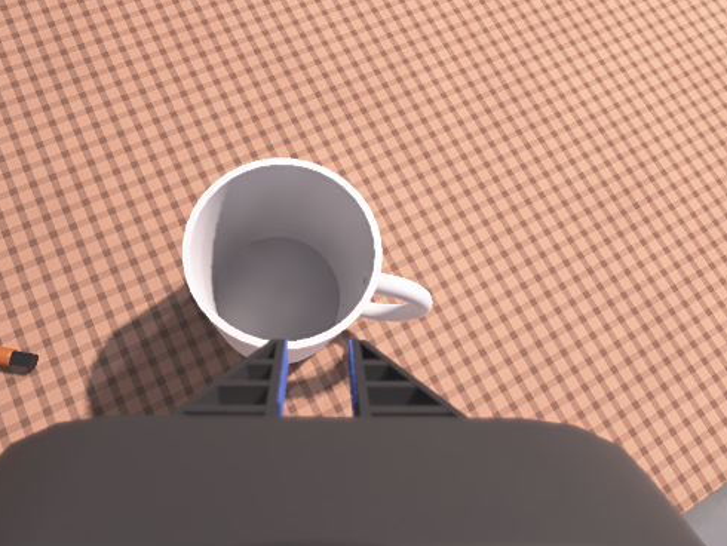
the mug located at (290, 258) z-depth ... 30.9 centimeters.
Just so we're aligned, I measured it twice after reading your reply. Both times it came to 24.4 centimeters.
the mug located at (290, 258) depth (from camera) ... 24.4 centimeters.
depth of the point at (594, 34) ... 32.1 centimeters.
